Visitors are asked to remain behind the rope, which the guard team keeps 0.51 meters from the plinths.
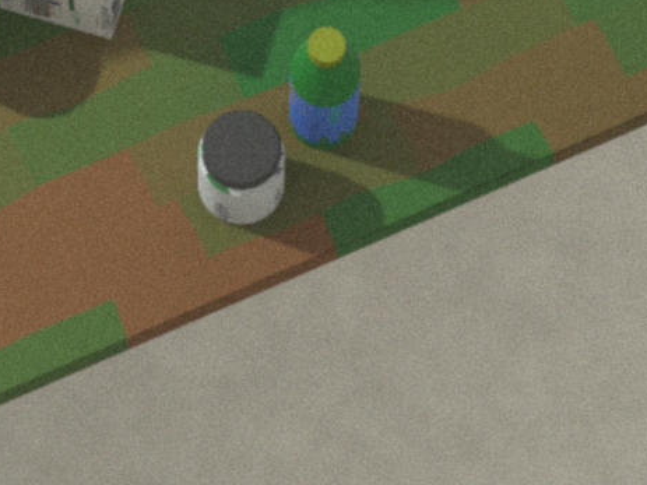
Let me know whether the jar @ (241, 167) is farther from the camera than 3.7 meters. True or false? true
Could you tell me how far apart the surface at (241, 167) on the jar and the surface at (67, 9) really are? 0.22 meters
